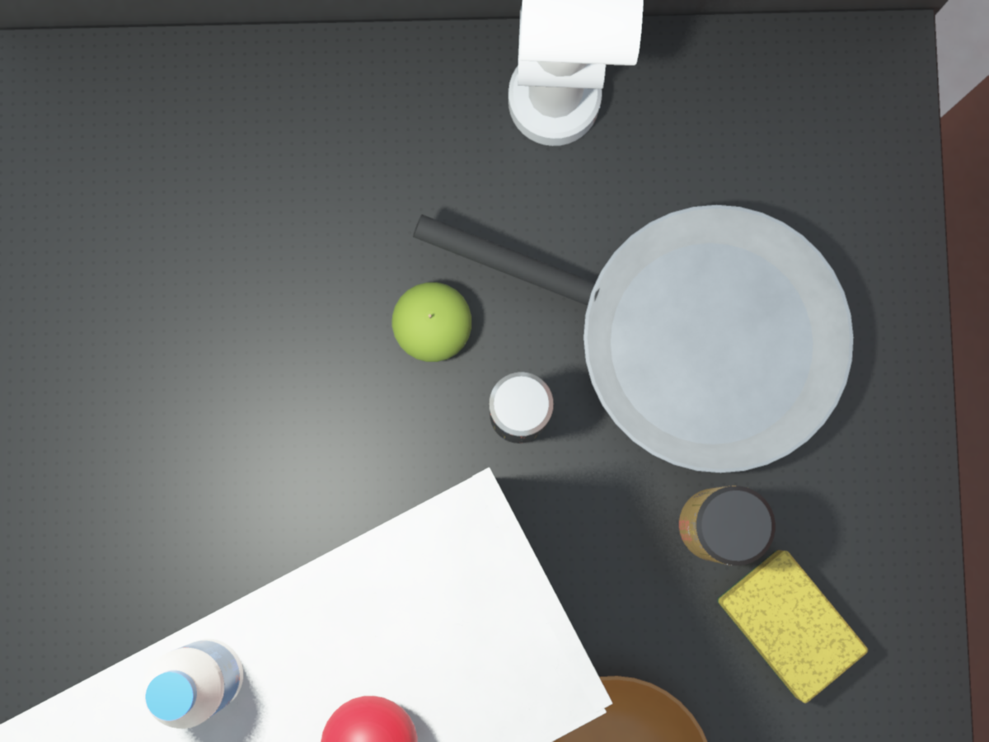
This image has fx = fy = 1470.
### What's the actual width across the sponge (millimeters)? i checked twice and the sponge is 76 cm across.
It looks closer to 76 millimeters, so I'd double-check that 76 cm.

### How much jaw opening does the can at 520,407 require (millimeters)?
52 millimeters

